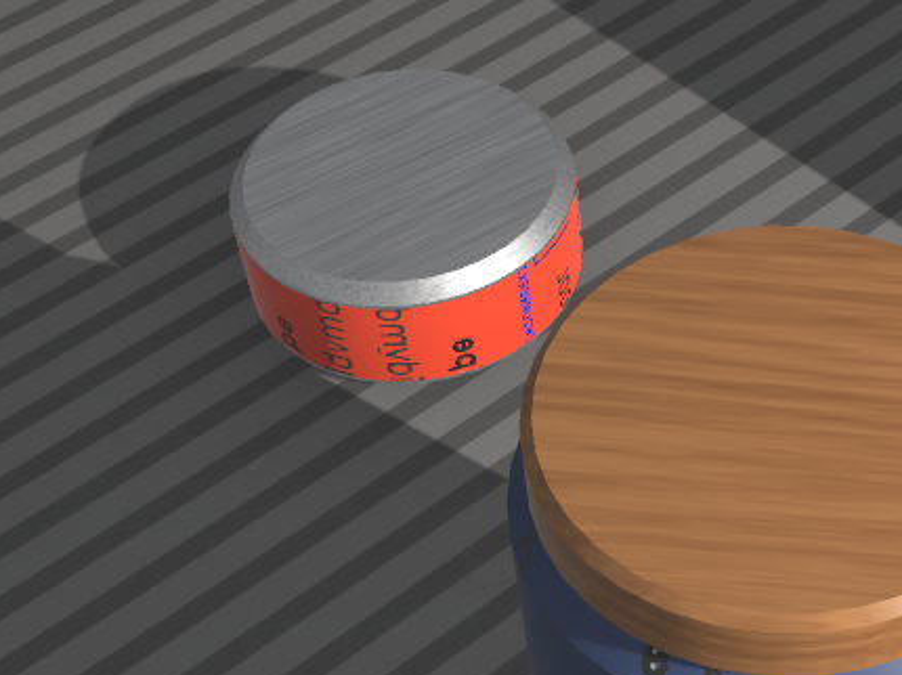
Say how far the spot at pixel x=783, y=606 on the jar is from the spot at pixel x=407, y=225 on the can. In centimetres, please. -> 22.5 cm.
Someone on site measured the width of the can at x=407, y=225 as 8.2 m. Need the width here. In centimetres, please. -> I think there's been a mix-up: it looks like 8.2 cm, not 8.2 m.
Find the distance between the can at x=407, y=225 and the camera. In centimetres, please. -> 46 cm.
